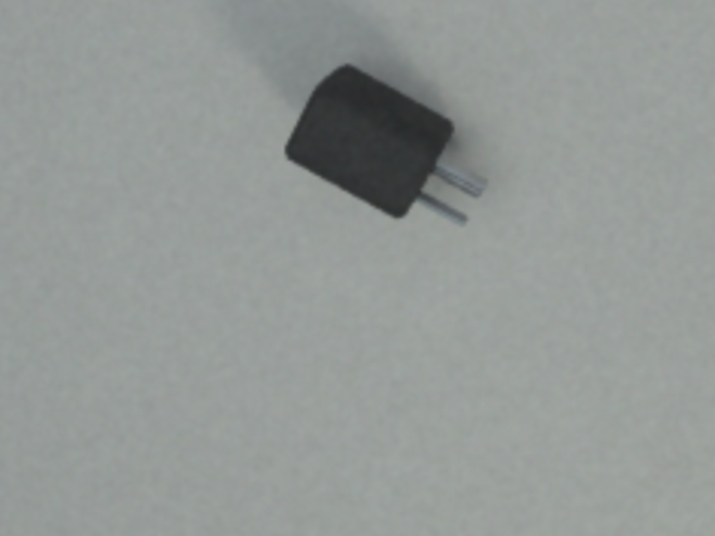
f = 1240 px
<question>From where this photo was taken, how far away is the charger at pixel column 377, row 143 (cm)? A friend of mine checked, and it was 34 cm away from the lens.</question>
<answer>34 cm</answer>
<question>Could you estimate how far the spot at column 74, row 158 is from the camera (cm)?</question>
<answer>about 40 cm</answer>
